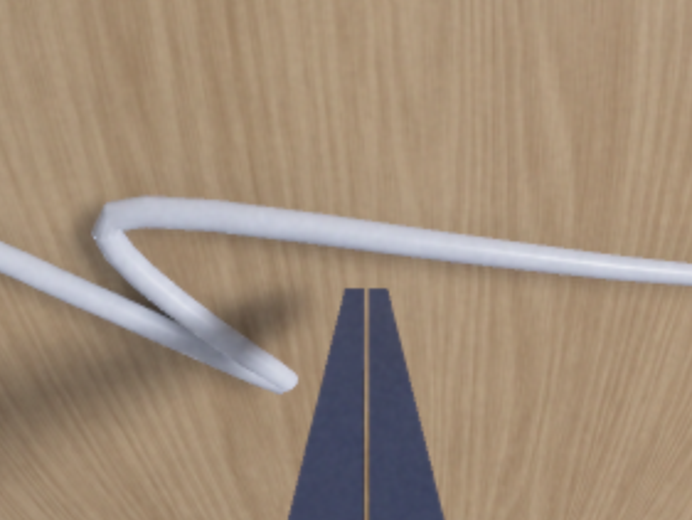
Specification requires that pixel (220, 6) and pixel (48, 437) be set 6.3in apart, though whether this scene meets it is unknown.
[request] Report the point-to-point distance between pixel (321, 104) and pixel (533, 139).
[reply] Roughly 1.8in.
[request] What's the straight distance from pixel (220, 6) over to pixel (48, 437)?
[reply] Roughly 4.9in.
